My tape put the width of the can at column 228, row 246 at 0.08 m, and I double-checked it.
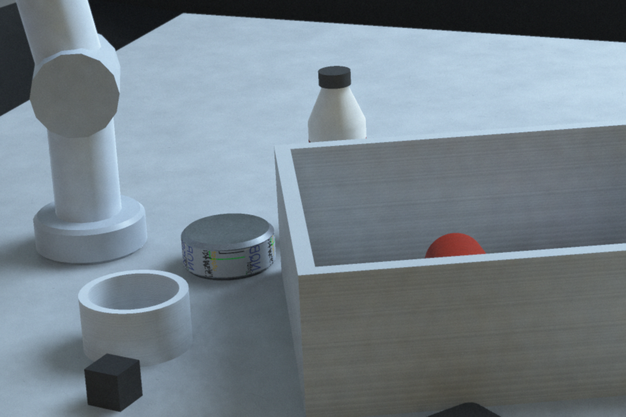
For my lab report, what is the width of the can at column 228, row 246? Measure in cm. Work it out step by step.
True size = 8.0 cm (as stated)
No estimate is needed, so the answer is 8.0 cm.
